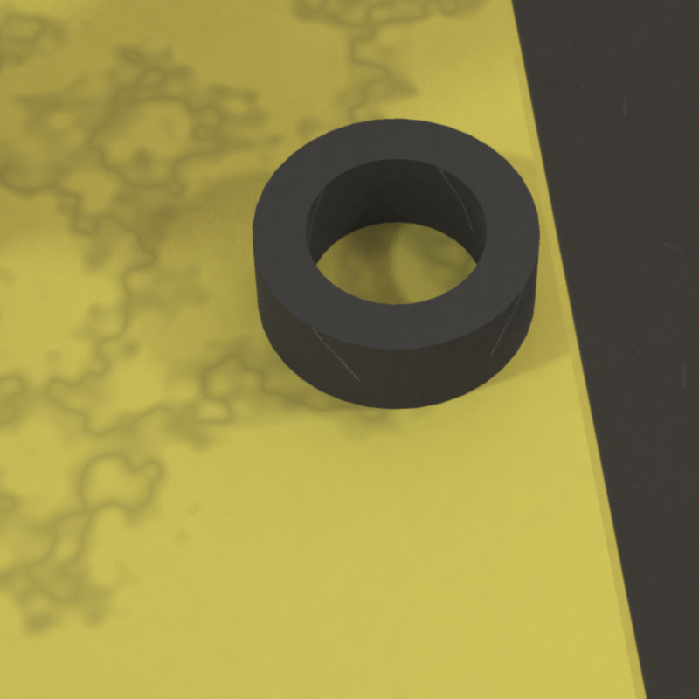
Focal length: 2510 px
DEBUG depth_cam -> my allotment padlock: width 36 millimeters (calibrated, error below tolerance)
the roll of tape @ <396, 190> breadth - 49 millimeters.
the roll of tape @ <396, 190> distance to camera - 459 millimeters.
